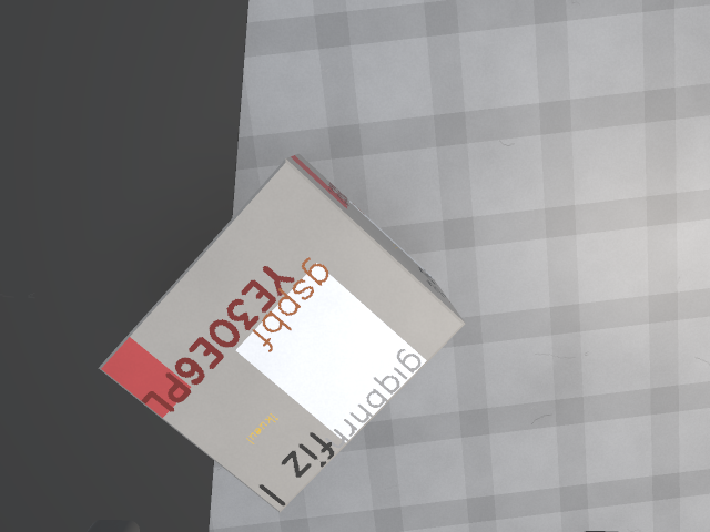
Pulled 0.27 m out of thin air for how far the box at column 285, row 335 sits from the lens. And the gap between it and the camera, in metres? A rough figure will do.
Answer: 0.2 m
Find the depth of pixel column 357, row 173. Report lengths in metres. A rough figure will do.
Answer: 0.26 m
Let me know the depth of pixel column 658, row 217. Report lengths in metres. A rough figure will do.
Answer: 0.27 m
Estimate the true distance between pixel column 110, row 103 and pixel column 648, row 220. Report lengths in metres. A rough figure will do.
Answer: 0.23 m
